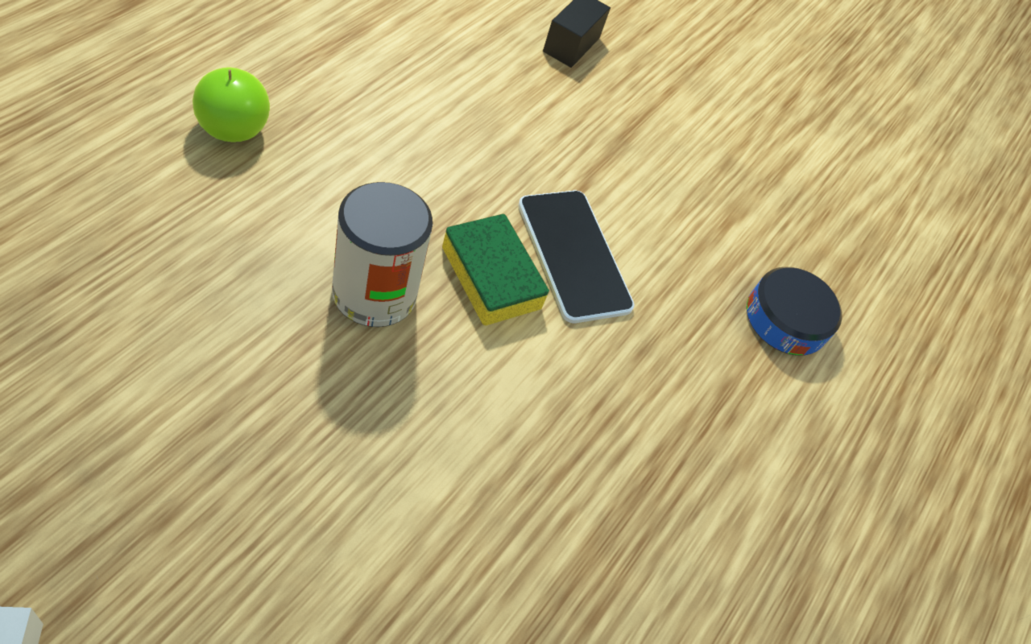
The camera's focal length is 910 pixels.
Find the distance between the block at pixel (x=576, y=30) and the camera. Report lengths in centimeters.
99.5 centimeters
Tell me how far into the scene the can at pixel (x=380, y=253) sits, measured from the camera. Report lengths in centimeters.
69.4 centimeters
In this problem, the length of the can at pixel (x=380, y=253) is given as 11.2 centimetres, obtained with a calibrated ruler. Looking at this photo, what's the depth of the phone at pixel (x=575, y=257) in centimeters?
78.5 centimeters
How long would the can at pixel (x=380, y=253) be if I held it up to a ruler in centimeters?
11.2 centimeters
